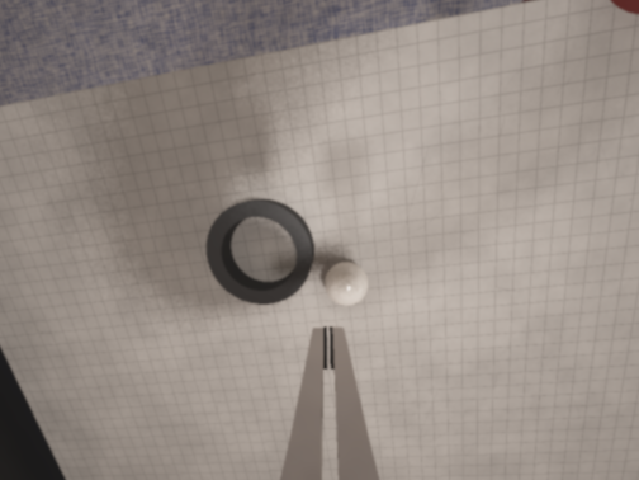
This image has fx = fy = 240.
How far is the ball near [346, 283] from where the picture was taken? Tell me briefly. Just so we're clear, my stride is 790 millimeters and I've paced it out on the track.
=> 221 millimeters.
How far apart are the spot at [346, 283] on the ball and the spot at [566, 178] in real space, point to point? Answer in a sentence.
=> My estimate is 229 millimeters.
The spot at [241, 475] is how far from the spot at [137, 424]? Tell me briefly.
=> approx 162 millimeters
